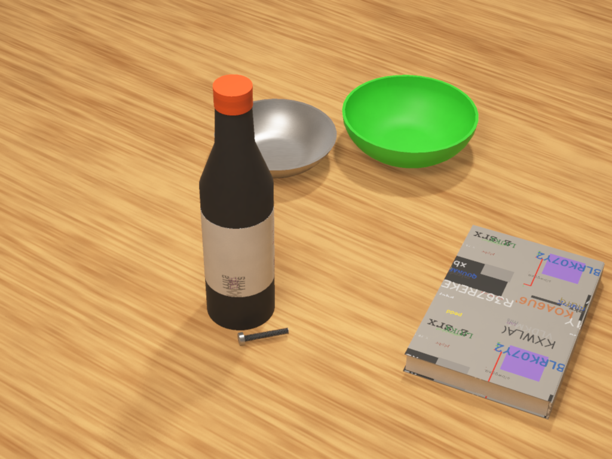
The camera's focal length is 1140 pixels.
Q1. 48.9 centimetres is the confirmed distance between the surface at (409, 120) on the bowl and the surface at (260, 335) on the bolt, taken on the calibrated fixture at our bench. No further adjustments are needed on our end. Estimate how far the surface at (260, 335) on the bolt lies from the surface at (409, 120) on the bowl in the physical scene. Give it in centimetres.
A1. 48.9 centimetres

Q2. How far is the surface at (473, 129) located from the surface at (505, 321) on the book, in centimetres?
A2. 34 centimetres

